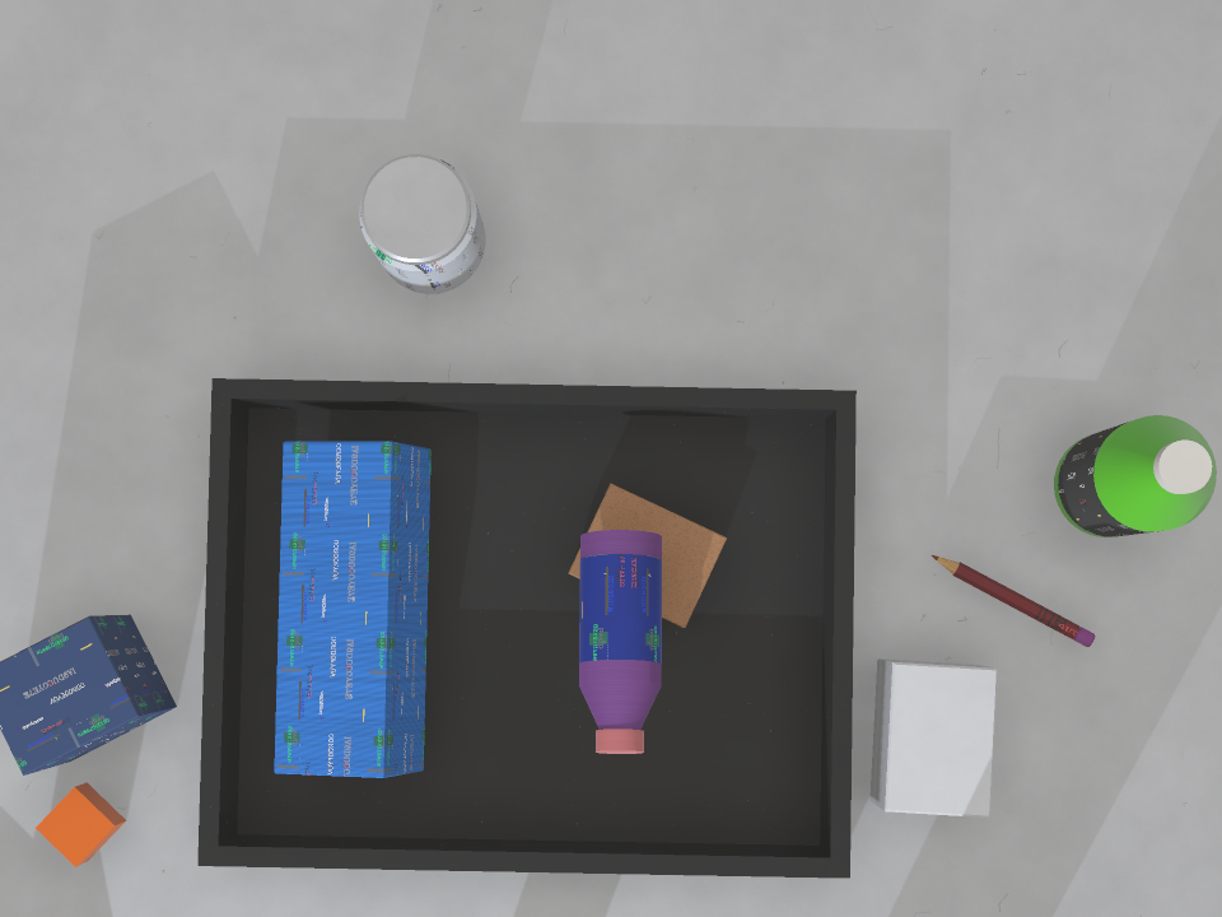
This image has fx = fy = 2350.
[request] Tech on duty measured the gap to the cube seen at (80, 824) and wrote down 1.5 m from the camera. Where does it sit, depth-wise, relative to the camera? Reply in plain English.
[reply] Using the given value, 1.5 m.
